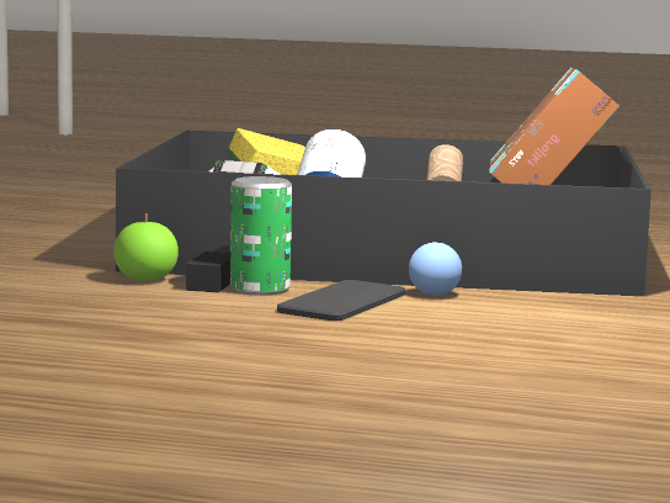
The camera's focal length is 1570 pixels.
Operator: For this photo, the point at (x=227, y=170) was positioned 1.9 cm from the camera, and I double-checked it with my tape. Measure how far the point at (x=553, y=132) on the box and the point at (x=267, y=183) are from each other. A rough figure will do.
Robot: 0.4 m
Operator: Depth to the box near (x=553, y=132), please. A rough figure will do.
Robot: 1.9 m
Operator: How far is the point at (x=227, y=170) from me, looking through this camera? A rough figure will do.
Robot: I think there's been a mix-up: it looks like 1.9 m, not 1.9 cm.
